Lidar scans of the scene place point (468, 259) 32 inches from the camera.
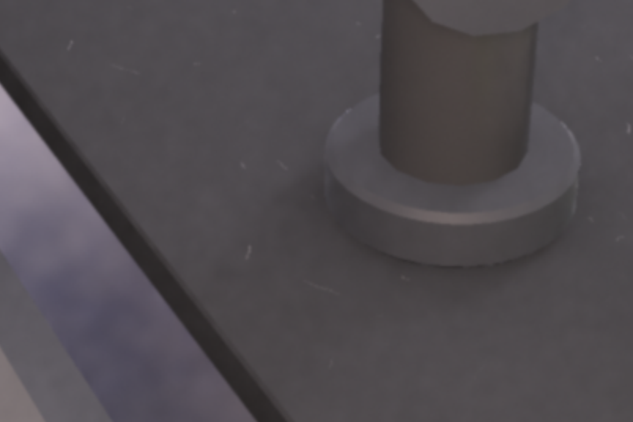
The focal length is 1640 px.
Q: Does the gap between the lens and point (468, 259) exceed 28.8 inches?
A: yes
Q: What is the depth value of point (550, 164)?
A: 32.9 inches
